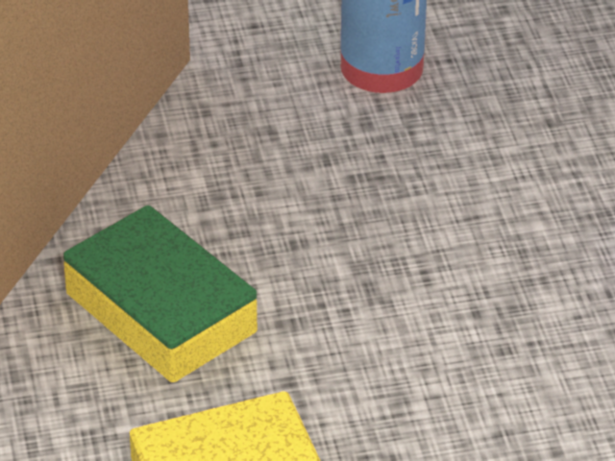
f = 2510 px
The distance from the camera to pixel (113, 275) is 1.4 m.
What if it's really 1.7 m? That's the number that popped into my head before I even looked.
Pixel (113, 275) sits 1.4 m from the camera.
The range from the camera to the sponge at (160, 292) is 1.4 m.
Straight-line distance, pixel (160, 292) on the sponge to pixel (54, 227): 0.1 m.
